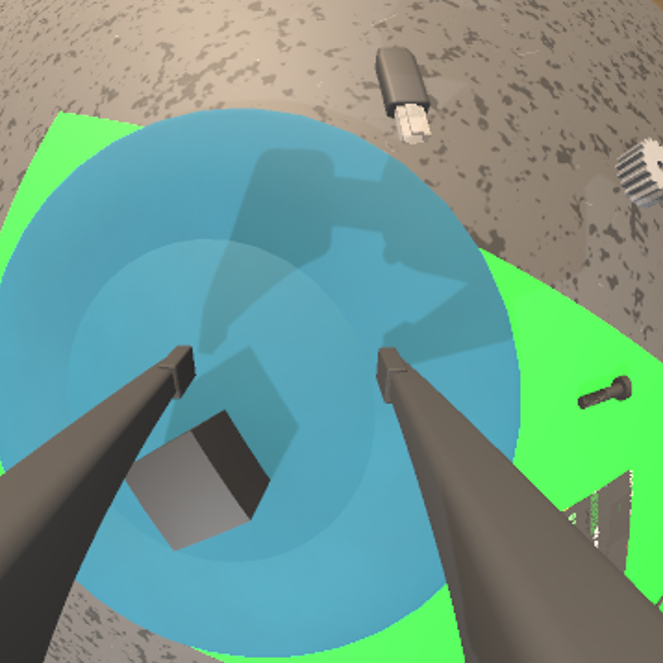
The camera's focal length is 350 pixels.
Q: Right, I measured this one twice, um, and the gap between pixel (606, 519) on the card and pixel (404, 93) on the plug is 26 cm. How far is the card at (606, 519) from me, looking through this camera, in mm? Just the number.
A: 146
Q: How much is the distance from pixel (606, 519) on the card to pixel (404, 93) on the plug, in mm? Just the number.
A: 260
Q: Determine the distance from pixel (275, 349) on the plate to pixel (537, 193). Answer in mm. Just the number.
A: 152
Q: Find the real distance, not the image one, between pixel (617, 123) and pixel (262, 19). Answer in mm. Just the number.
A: 240
